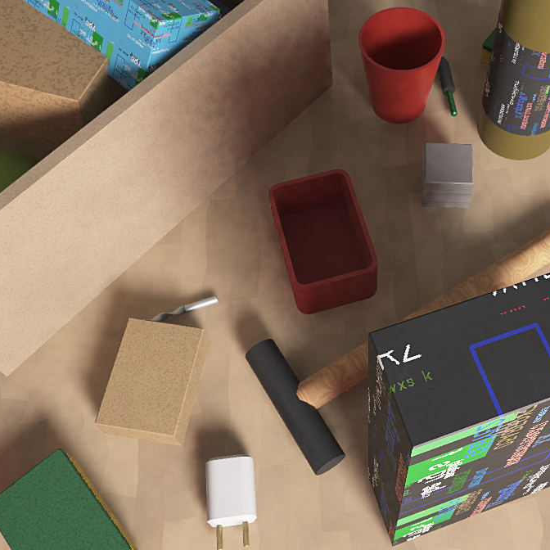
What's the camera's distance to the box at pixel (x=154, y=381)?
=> 61.1 cm
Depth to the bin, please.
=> 70.1 cm
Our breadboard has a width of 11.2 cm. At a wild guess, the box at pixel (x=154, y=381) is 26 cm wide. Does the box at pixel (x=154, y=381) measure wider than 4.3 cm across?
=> yep
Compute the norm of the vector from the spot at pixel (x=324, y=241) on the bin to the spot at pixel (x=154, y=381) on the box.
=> 19 cm
